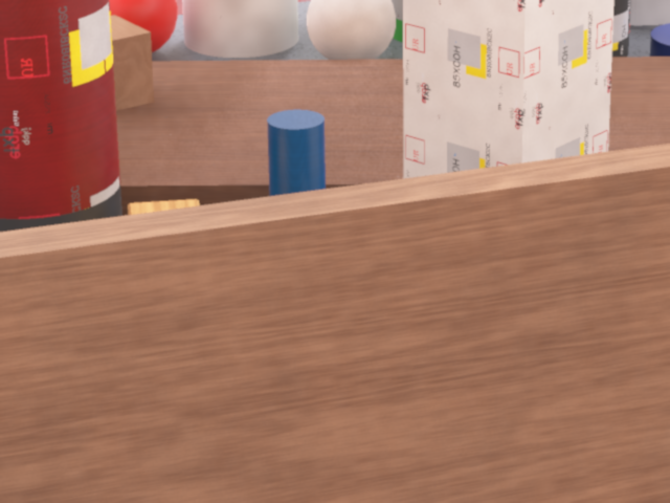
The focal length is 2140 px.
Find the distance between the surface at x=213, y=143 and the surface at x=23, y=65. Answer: Approx. 205 millimeters.
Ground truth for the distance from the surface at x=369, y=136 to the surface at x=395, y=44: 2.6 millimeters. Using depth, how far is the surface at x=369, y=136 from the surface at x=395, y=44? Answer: 2.6 millimeters can't be right. It looks like about 220 millimeters.
